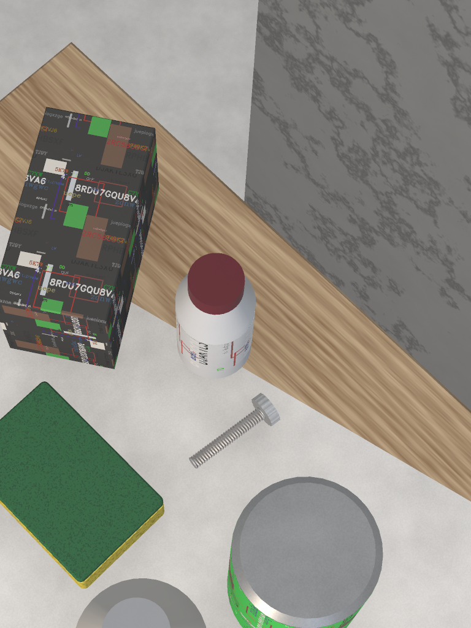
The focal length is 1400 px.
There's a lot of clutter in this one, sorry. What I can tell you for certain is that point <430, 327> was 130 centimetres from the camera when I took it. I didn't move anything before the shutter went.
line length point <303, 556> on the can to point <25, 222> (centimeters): 24
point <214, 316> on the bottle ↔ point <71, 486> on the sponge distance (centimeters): 12
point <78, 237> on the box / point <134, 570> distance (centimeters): 19
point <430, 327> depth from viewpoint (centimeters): 130
